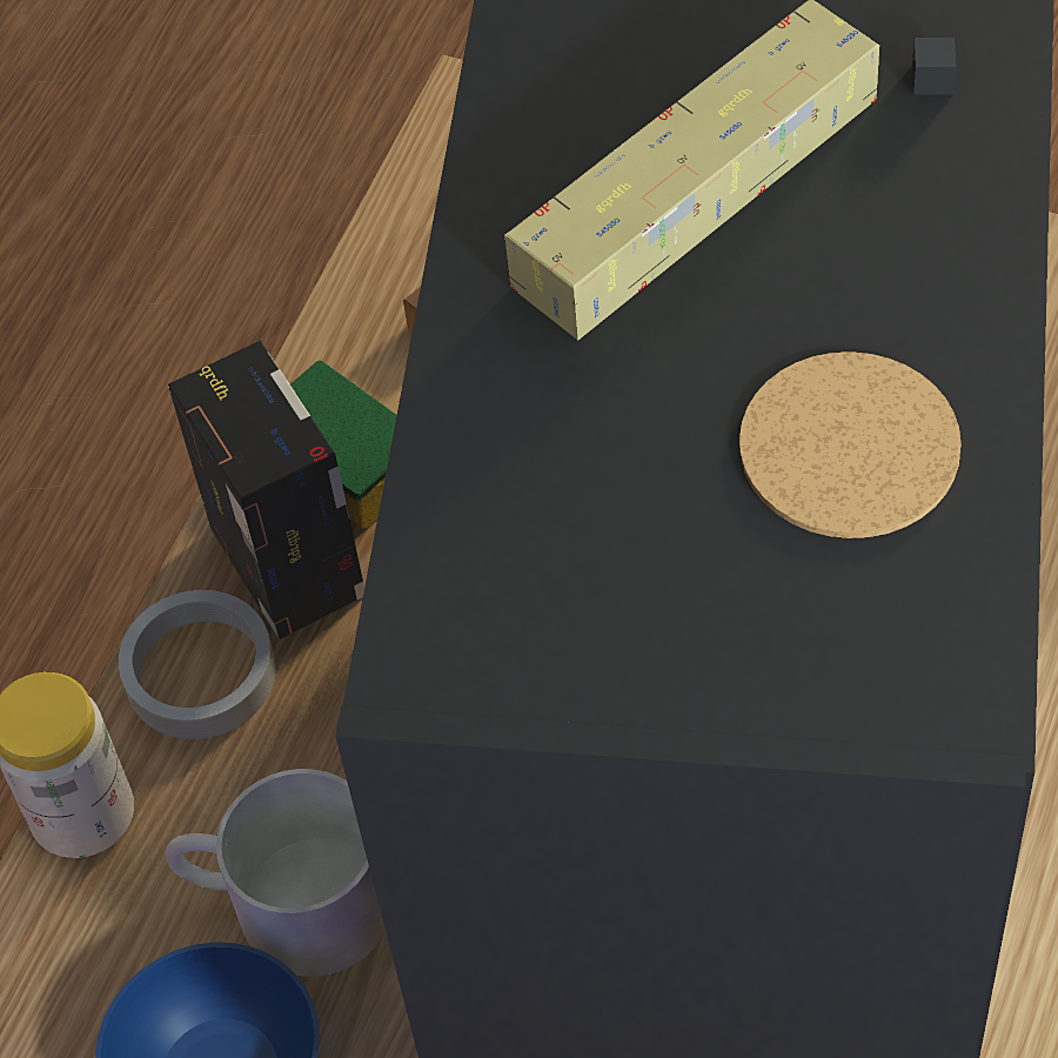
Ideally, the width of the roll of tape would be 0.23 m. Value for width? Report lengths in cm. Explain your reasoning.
Distance from the camera ~ 165.6 cm
Endpoints: (125, 688), (269, 640)
Size in the image = sqrt((269 - 125)**2 + (688 - 640)**2) = 152 px
Focal length ~ 2700 px
Real size = distance from the camera * size in the image / focal length = 165.6 * 152 / 2700 = 9.3 cm
